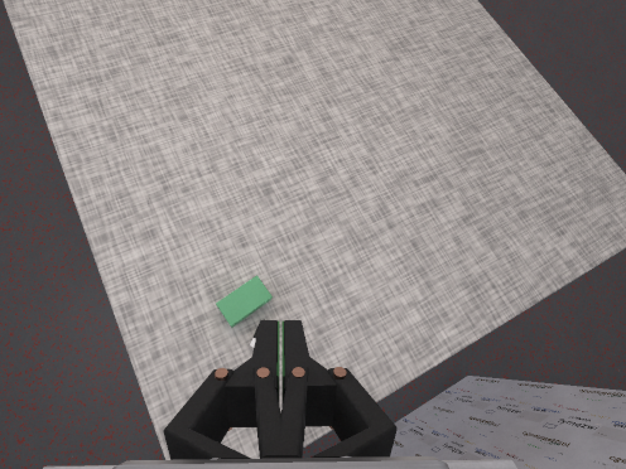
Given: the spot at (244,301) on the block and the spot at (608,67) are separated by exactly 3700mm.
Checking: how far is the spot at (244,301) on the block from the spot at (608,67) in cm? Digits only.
370
